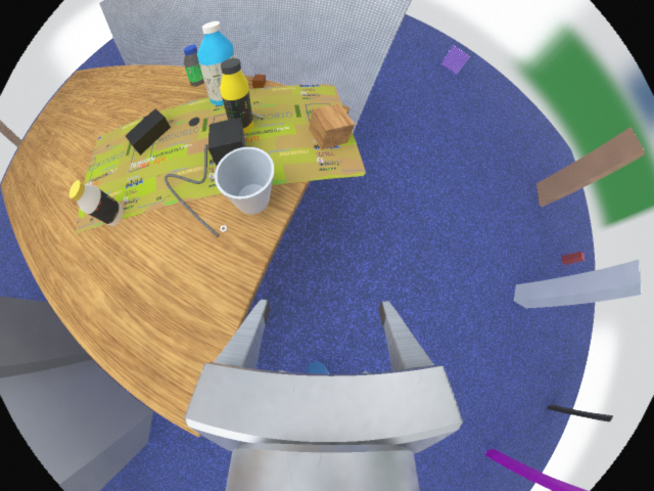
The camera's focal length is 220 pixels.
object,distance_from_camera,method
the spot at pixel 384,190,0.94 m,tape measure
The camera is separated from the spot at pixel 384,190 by 0.94 m.
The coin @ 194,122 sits 0.29 m from the camera.
